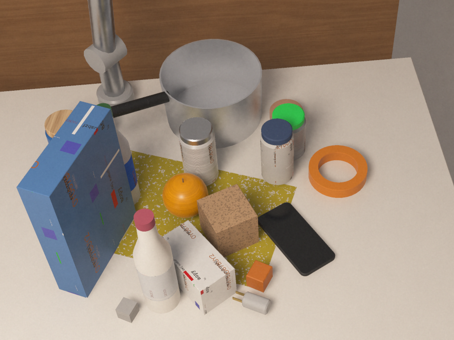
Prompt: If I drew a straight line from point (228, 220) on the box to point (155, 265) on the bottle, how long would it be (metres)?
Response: 0.18

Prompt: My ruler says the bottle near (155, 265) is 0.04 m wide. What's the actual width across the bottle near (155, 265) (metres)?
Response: 0.04

